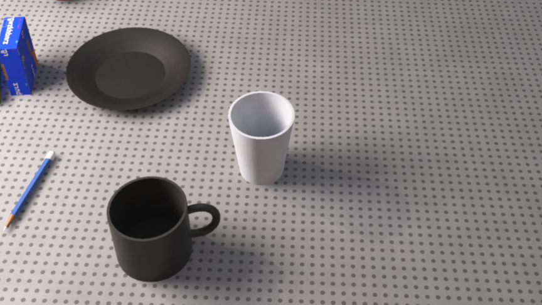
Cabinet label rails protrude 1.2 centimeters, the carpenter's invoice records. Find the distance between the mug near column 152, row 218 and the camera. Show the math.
Actual size ≈ 11.5 cm
Edge pixels: (114, 194), (189, 256)
Apparent size = sqrt((189 - 114)^2 + (256 - 194)^2) = 97 px
Focal length ≈ 730 px
Distance from the camera = focal length * actual size / apparent size = 730 * 11.5 / 97 = 86.5 cm
